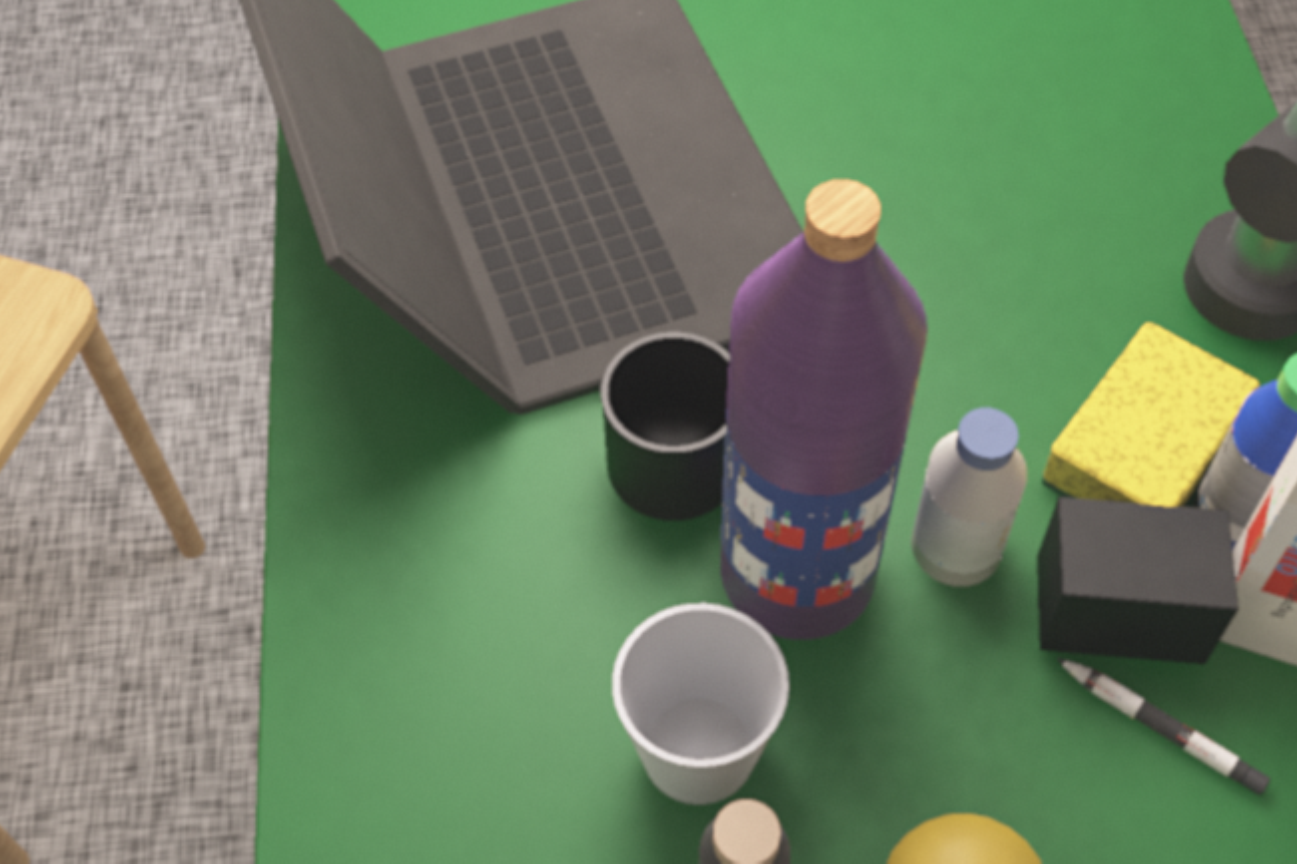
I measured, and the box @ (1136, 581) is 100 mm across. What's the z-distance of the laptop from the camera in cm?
108.8cm
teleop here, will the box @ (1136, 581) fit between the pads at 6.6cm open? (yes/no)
No
